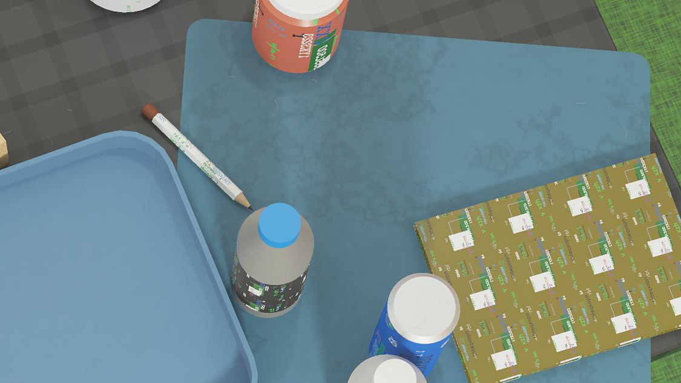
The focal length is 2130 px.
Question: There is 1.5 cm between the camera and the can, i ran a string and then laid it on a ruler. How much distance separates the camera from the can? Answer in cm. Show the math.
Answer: 1.5 cm can't be right, so I'll go by the picture.
True size ≈ 5.1 cm
Endpoints: (383, 308), (449, 335)
Size in pixels = √((449 − 383)² + (335 − 308)²) = 71 px
Distance from the camera = focal length × true size ÷ size in pixels = 2130 × 5.1 ÷ 71 = 153.0 cm
